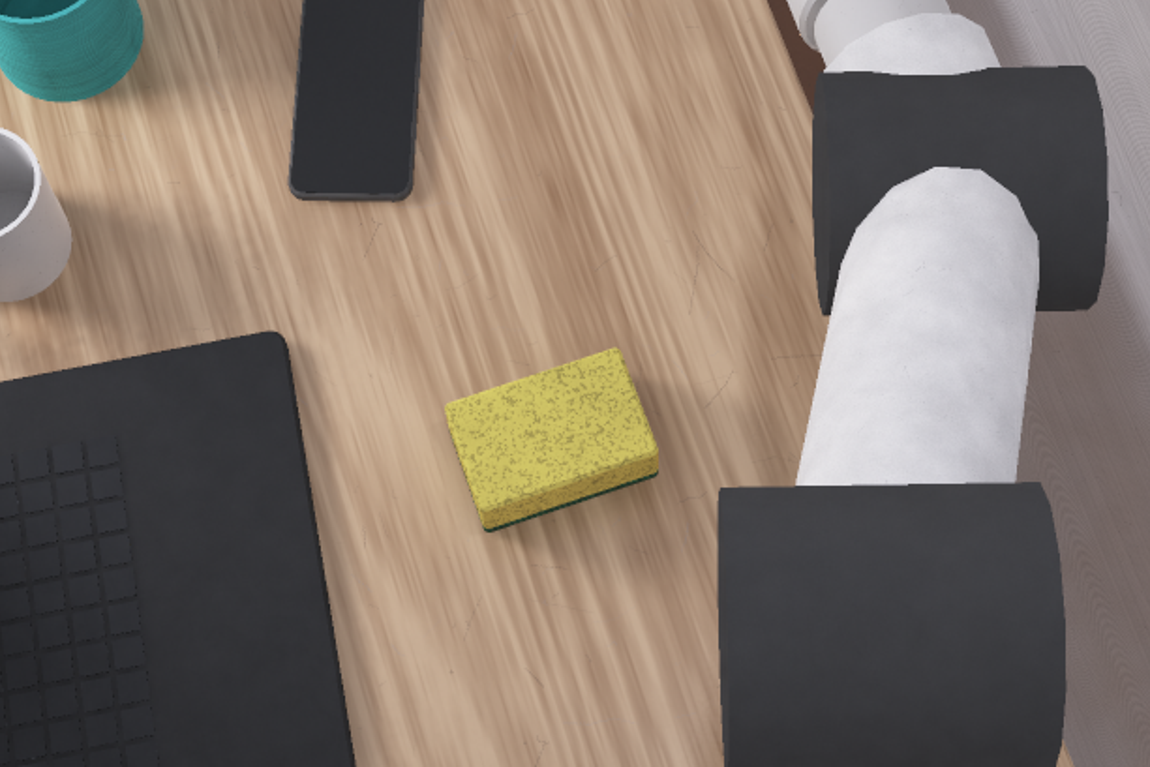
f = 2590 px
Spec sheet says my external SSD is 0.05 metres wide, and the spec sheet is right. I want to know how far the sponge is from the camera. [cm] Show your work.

Real span ≈ 9.9 cm
Opposite edges: (464, 469), (642, 410)
Span in pixels = √((642 - 464)² + (469 - 410)²) = 188 px
Distance from the camera = focal length · real span / span in pixels = 2590 · 9.9 / 188 = 136.4 cm
